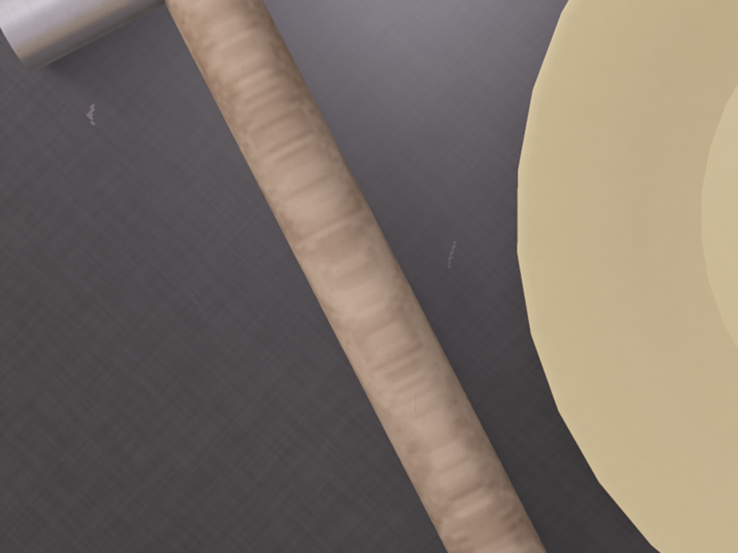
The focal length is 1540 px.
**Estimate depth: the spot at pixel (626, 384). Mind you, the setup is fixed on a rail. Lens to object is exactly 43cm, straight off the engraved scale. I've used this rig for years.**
43cm.

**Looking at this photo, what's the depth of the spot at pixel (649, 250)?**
43.6cm.

